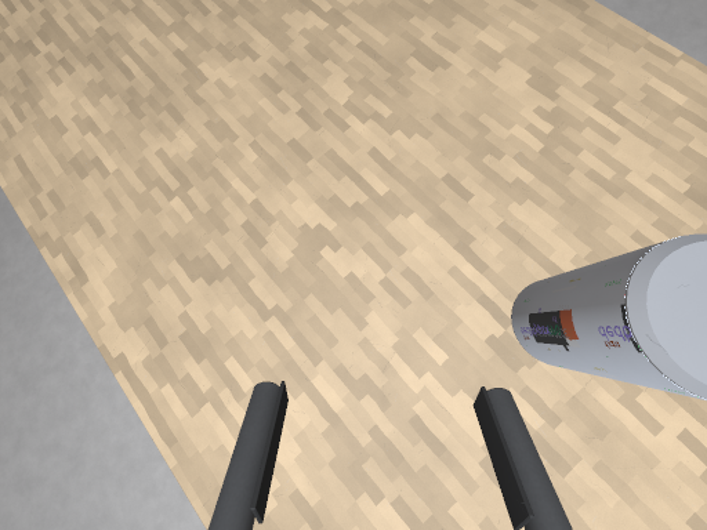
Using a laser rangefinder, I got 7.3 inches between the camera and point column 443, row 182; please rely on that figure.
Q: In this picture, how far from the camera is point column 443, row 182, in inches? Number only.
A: 7.3
